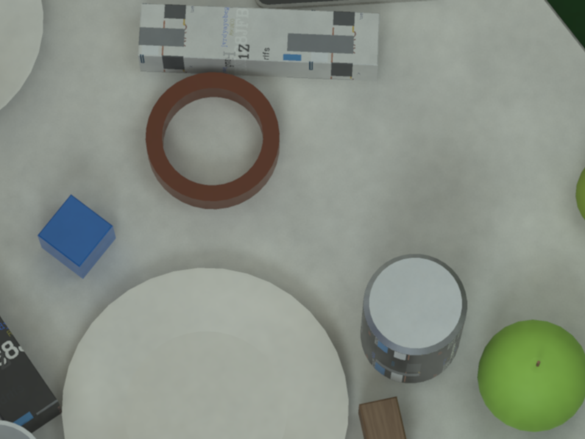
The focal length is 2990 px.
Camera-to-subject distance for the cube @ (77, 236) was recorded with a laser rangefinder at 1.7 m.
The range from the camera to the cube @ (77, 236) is 1.7 m.
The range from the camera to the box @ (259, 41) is 1.7 m.
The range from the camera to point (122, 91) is 1.8 m.
